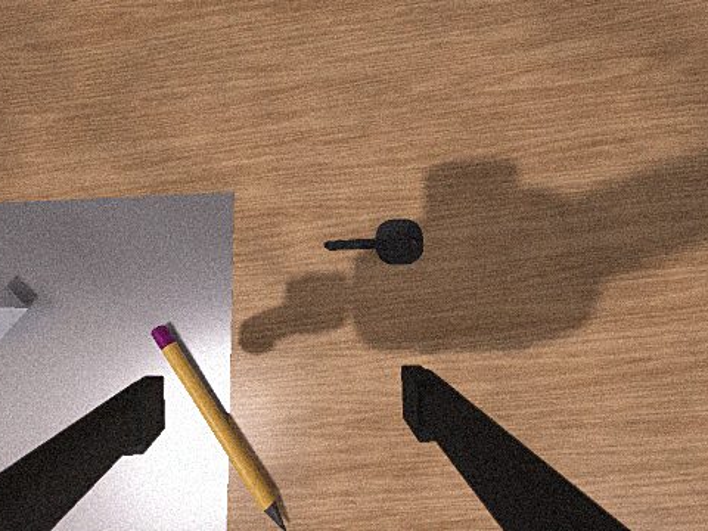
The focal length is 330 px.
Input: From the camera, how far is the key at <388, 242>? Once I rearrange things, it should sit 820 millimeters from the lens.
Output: 203 millimeters
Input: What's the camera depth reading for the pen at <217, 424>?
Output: 173 millimeters
